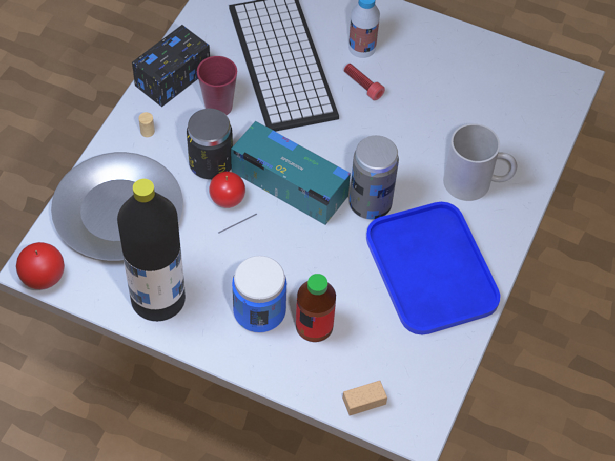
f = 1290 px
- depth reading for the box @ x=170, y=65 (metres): 2.3
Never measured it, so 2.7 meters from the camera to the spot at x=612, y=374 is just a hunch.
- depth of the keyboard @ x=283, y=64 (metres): 2.3
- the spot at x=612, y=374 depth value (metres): 2.8
